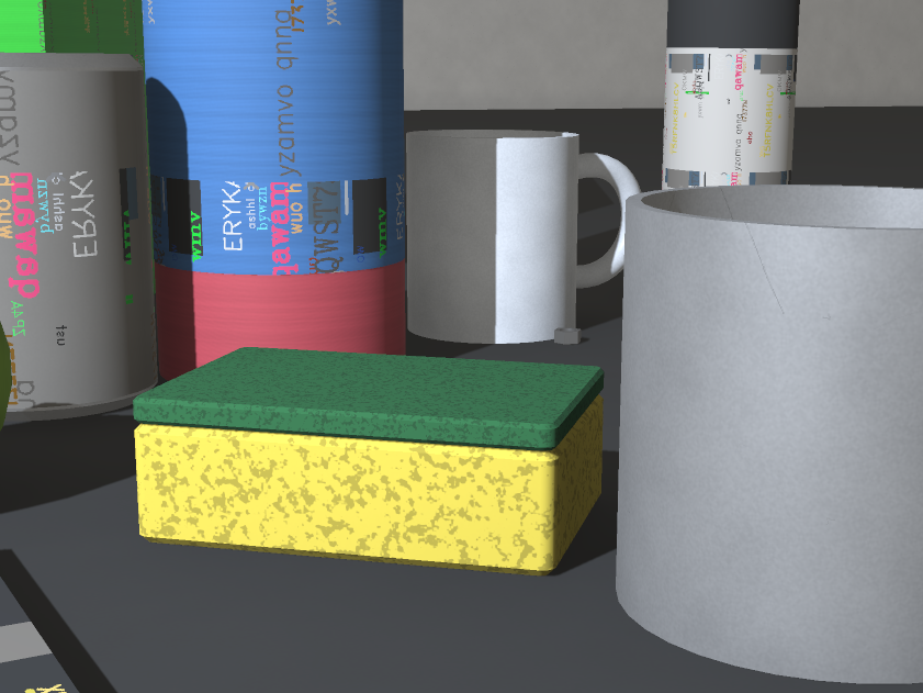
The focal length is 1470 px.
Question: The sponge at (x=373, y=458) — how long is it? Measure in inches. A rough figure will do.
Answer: approximately 4 inches

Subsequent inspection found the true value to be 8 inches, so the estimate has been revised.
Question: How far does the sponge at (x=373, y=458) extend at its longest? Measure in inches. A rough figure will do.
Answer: 8 inches

